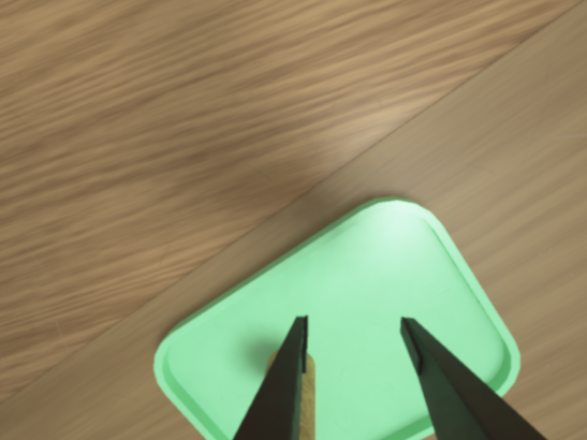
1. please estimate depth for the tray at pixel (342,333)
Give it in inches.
9
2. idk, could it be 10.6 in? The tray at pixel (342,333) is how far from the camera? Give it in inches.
9
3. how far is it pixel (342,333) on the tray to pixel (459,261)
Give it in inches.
3.4
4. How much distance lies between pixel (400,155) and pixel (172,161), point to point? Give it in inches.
5.4
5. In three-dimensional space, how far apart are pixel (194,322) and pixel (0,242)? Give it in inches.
5.4
